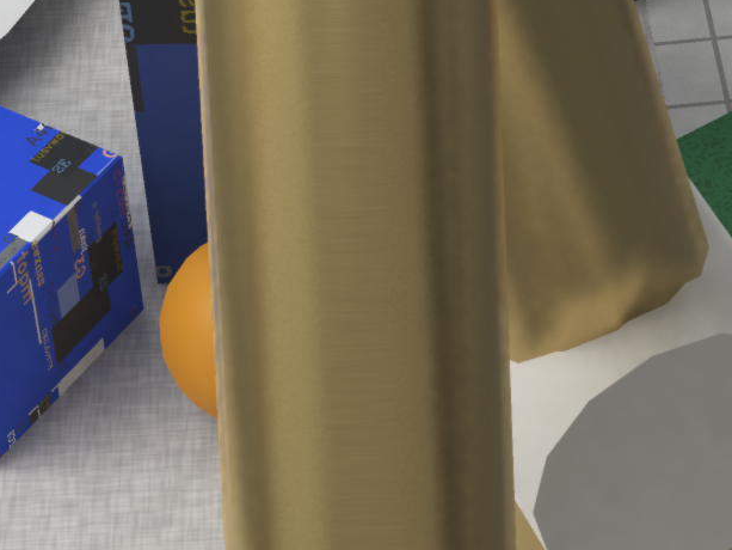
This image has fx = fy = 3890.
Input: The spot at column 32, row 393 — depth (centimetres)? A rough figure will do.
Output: ~116 cm
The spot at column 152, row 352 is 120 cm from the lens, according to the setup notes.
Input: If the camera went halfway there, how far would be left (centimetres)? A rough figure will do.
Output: 60 cm
